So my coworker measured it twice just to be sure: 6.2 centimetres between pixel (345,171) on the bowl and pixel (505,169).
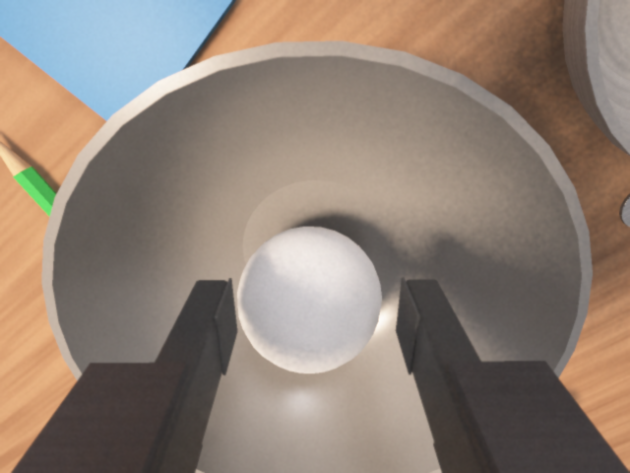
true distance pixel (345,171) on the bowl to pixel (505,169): 6.2 centimetres
